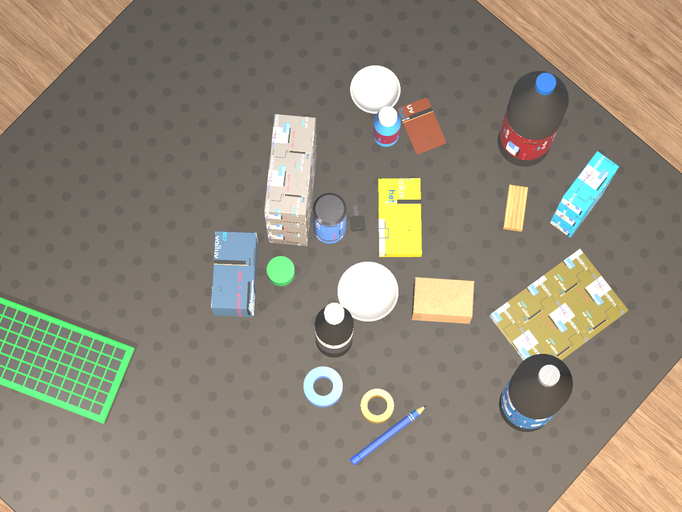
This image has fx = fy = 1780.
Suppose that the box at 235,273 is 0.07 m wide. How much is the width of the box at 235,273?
0.07 m
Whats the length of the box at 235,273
0.14 m
